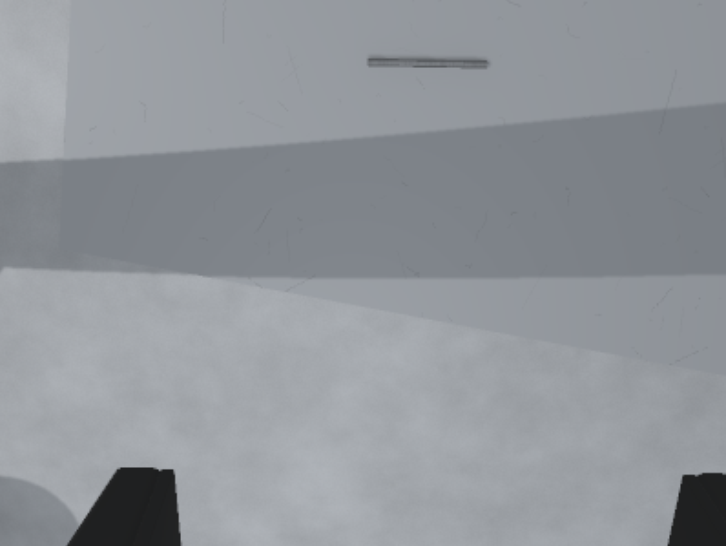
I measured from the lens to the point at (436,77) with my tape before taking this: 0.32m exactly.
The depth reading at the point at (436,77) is 0.32m.
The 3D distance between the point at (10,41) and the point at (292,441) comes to 0.221m.
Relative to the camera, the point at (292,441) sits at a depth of 0.389m.
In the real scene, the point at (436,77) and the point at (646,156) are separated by 0.095m, point to point.
